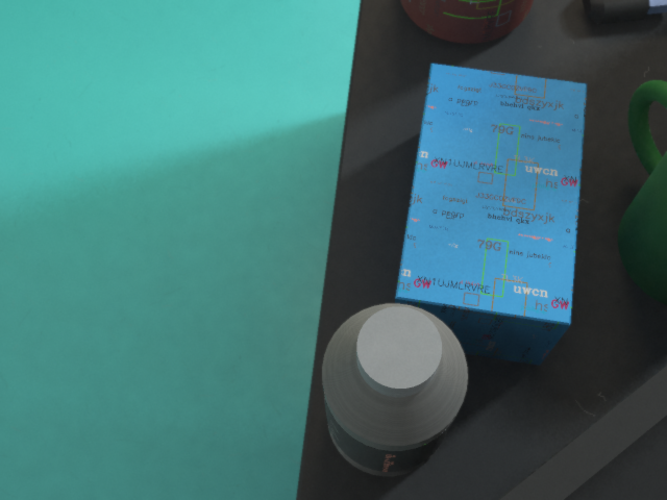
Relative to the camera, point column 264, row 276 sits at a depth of 1.19m.
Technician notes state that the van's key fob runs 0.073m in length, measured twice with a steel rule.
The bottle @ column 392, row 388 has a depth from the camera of 0.3m.
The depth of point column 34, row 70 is 1.33m.
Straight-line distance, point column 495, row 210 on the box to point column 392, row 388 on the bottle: 0.12m.
